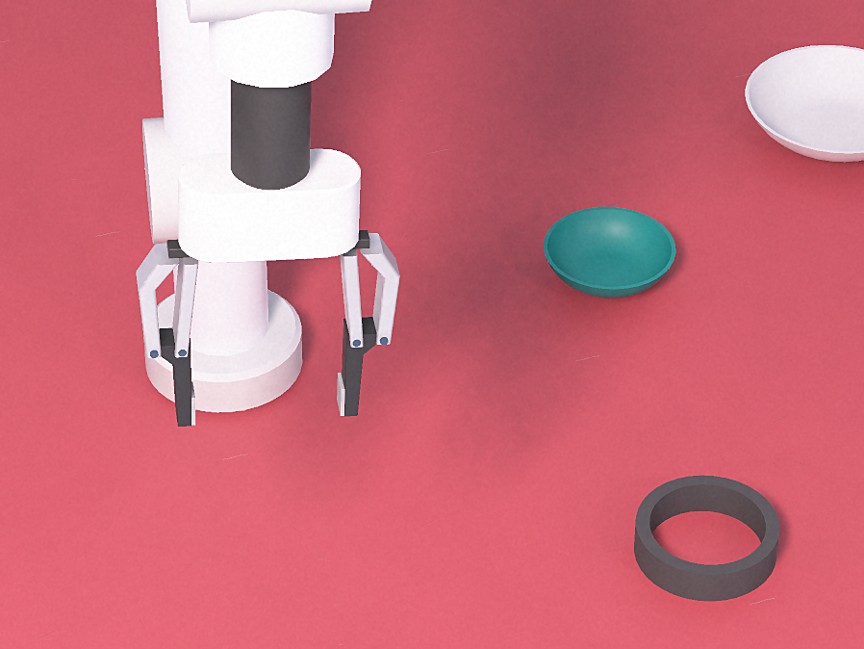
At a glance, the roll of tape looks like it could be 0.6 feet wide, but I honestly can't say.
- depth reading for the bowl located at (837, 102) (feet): 8.1
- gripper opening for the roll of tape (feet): 0.3
